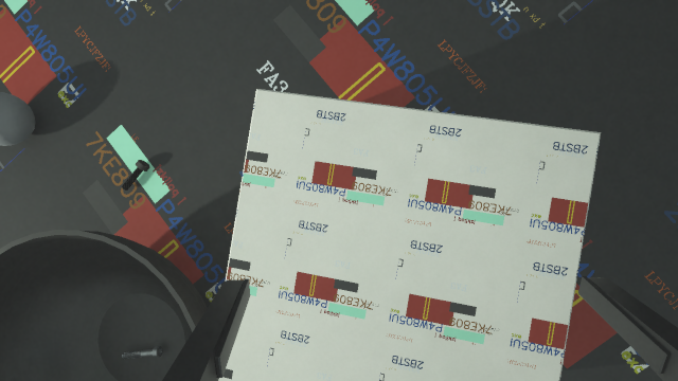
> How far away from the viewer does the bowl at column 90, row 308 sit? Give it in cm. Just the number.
29.6
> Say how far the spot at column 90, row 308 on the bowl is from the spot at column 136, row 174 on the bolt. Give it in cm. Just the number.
10.7
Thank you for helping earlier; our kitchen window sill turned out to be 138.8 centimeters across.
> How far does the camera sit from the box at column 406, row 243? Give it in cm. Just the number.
17.5
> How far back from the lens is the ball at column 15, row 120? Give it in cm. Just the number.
28.7
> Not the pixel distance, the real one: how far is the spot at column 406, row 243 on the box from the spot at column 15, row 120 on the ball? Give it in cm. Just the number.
29.7
